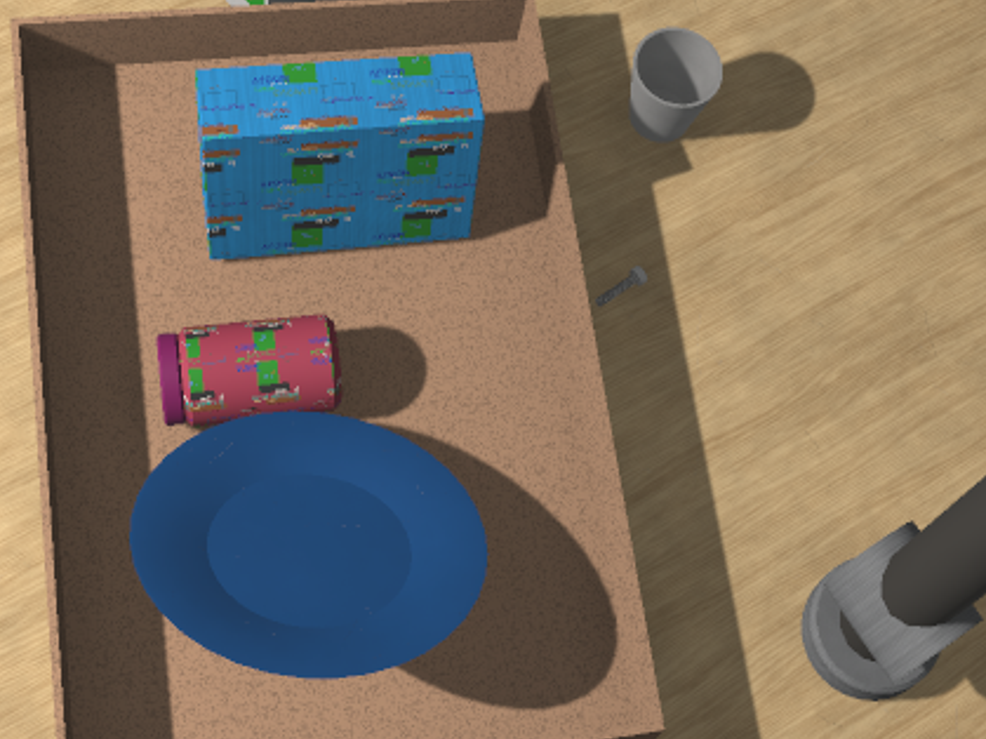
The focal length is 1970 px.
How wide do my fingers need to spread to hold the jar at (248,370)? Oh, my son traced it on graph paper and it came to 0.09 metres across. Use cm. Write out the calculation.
True span = 9.0 cm, as given
So the width is 9.0 cm.
